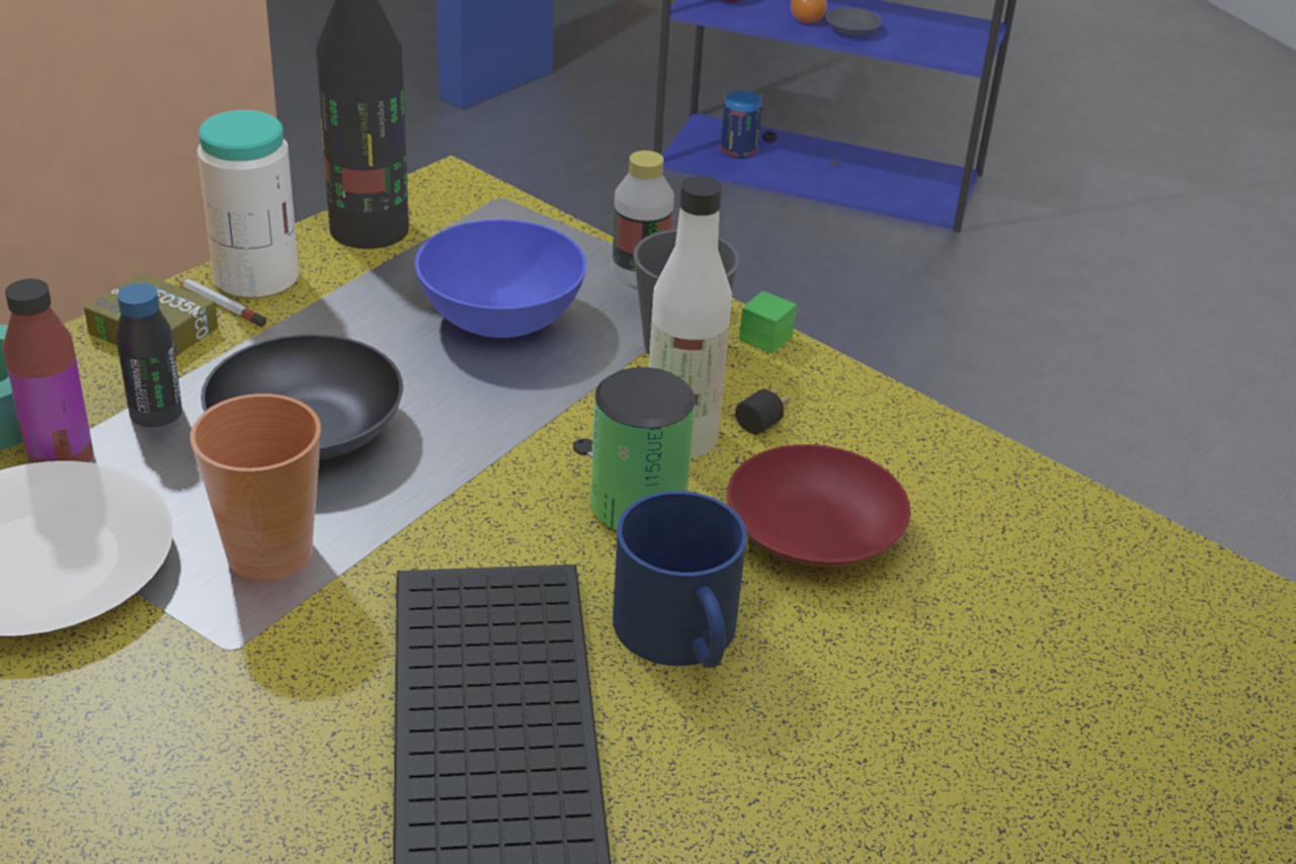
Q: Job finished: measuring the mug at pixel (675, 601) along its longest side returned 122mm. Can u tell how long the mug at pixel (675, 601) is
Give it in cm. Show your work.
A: True size = 12.2 cm (given)
So the length is 12.2 cm.
